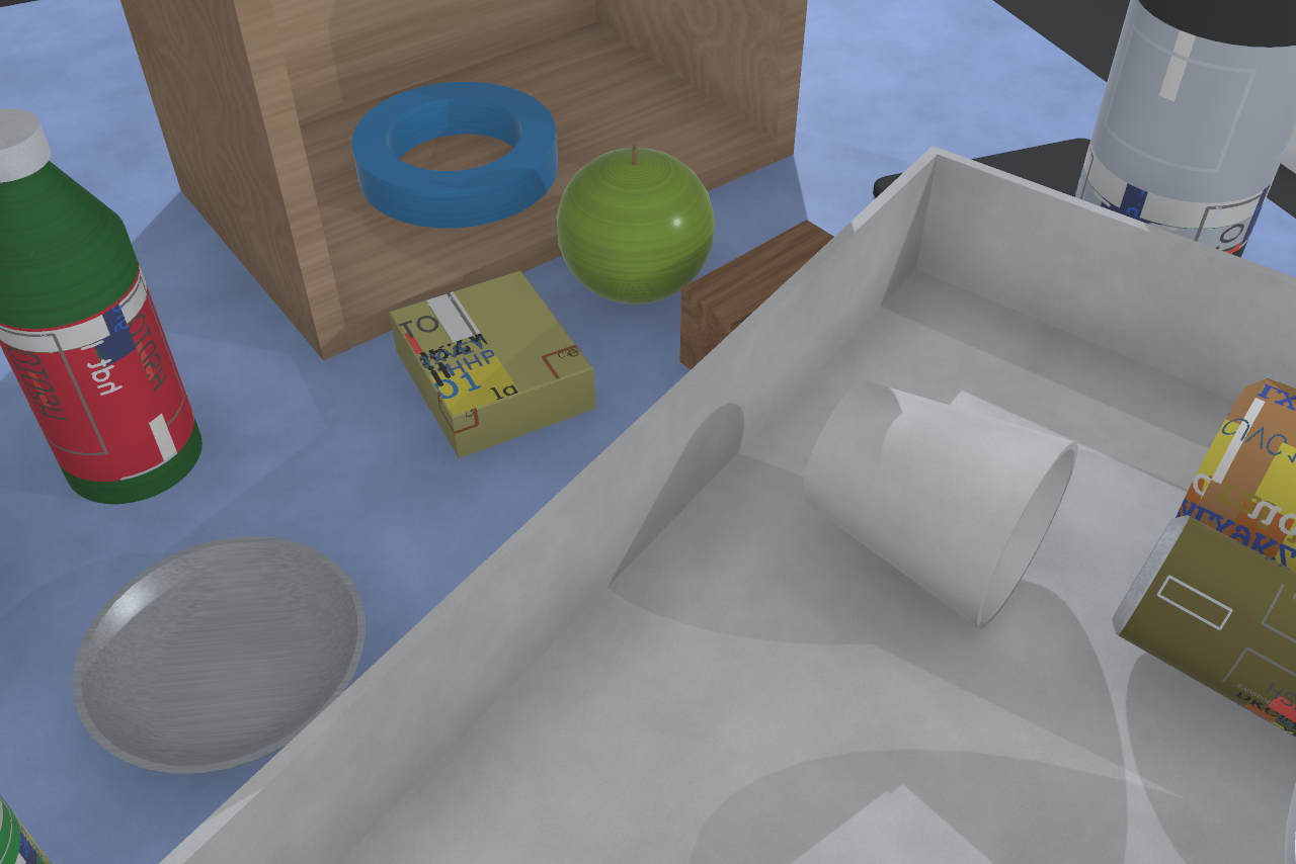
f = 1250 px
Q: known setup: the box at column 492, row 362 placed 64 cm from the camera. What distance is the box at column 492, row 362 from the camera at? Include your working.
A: Distance ≈ 64.0 cm (as stated)
There's nothing to calculate: the depth is 64.0 cm.
